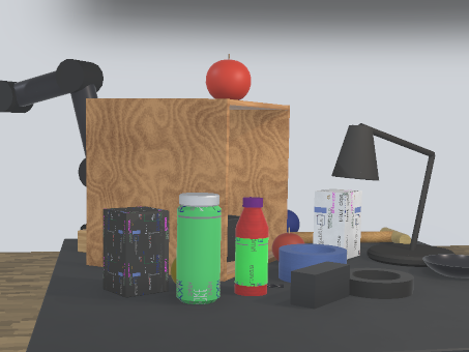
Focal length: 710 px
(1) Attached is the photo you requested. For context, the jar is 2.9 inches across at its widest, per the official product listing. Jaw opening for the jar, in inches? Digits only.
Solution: 2.9
